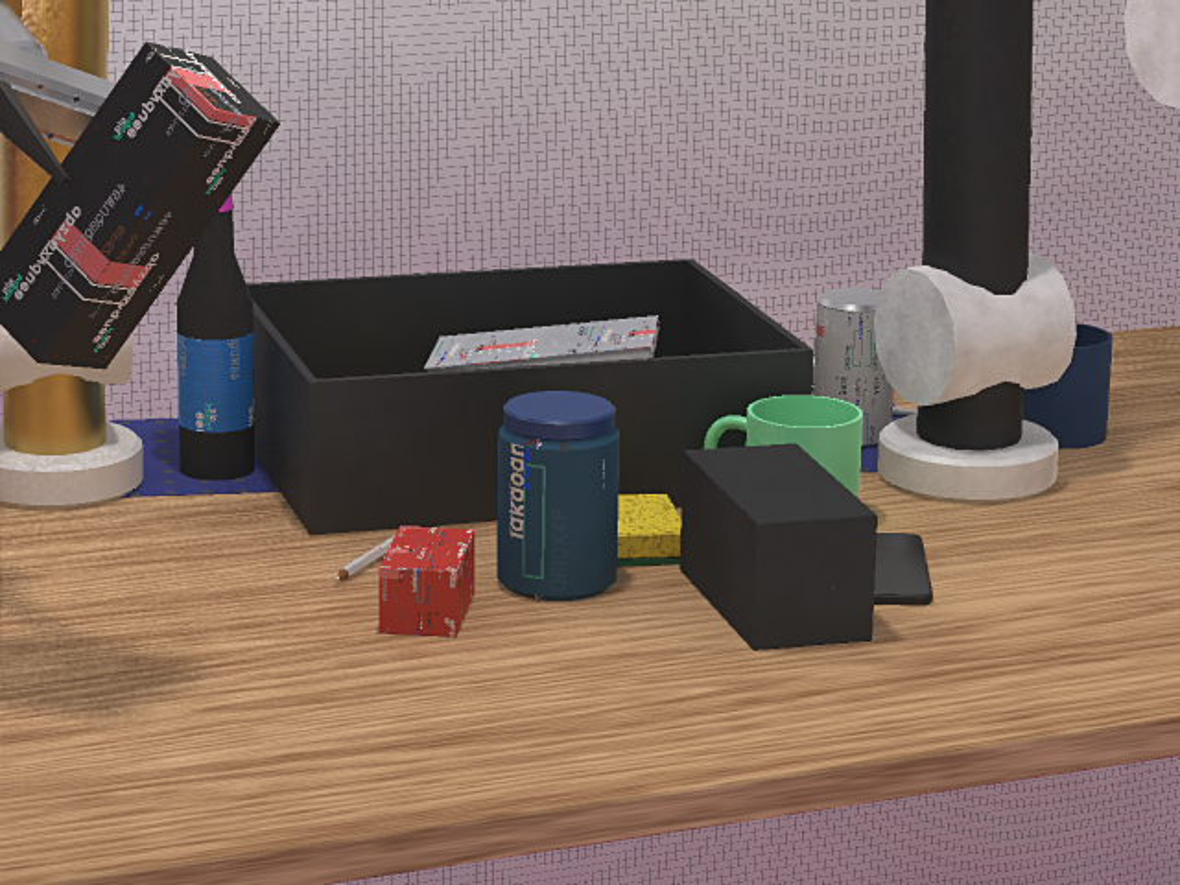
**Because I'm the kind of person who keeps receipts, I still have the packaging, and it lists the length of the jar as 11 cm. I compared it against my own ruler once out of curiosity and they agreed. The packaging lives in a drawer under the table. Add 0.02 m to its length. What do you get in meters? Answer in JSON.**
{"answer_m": 0.13}

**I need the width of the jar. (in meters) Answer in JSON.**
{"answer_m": 0.06}

